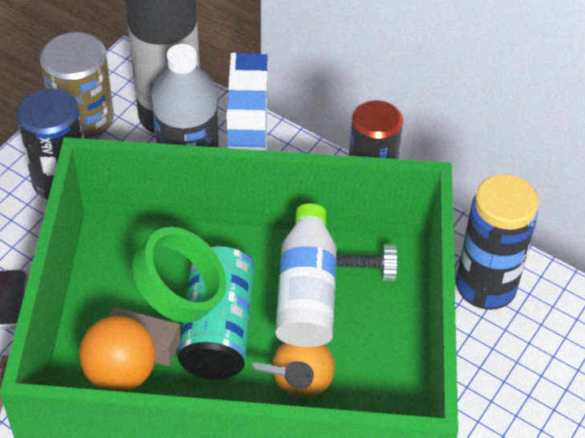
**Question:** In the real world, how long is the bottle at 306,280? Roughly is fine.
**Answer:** Looks like 0.14m.

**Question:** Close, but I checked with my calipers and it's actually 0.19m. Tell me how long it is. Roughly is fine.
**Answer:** It's 0.19m.

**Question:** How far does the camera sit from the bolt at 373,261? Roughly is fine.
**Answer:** 1.73m from the camera.

